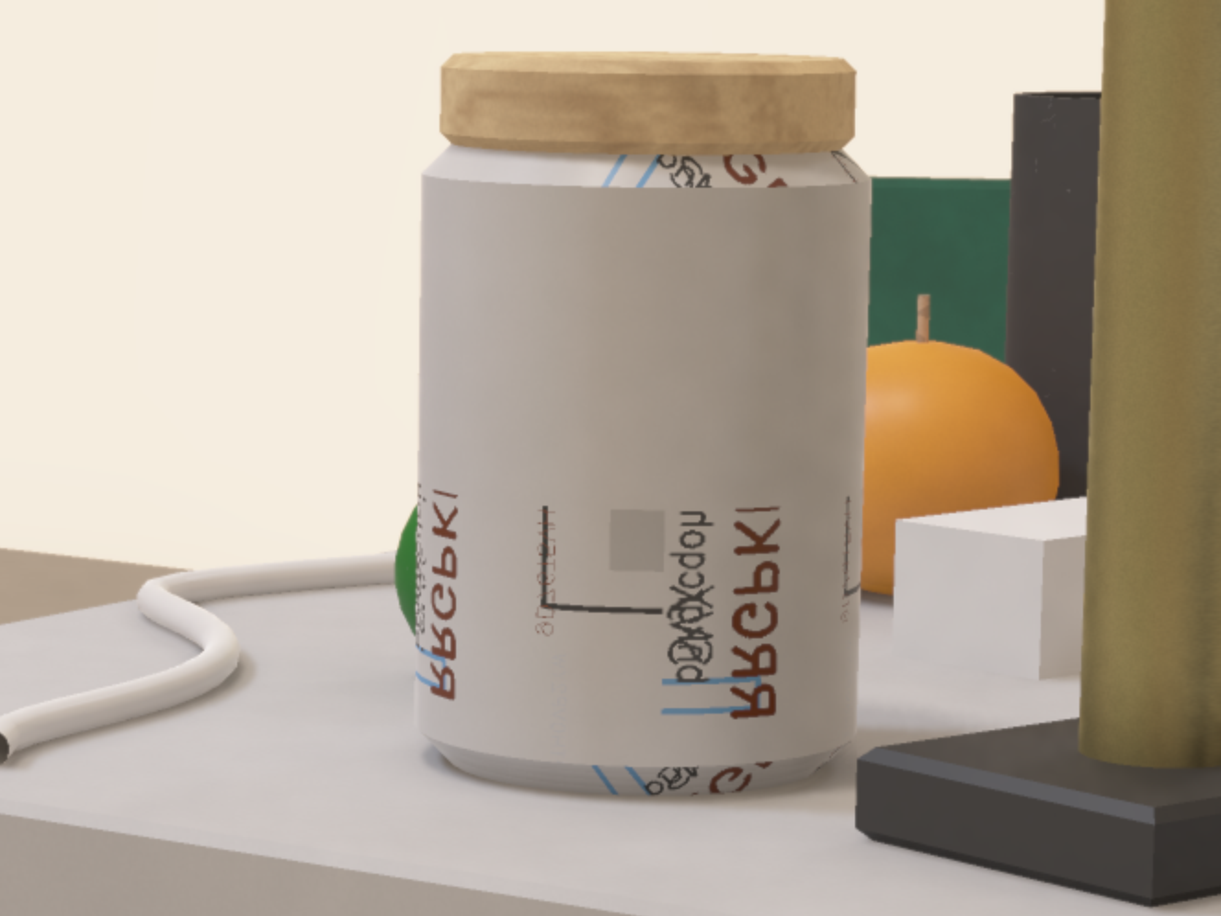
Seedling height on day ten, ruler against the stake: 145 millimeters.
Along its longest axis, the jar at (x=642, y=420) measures 121 millimeters.
